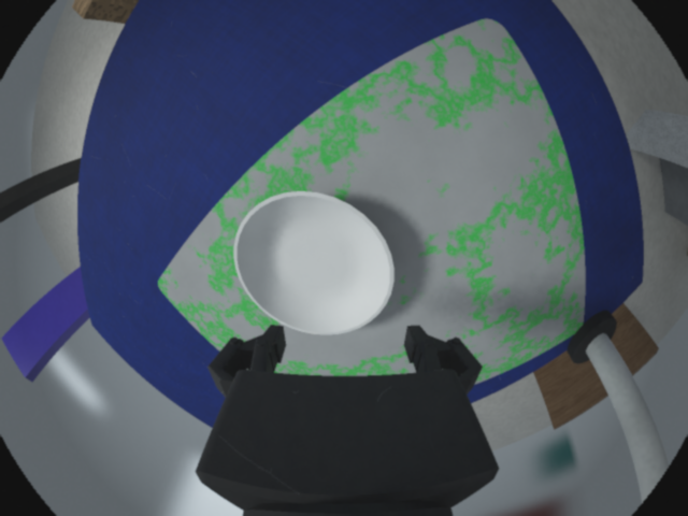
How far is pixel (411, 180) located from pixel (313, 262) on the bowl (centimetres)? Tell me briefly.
Looks like 10.5 cm.
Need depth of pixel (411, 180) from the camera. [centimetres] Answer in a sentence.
The camera is 16.3 cm from pixel (411, 180).
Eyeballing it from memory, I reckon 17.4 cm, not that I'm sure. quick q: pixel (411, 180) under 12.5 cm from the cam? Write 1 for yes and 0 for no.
0
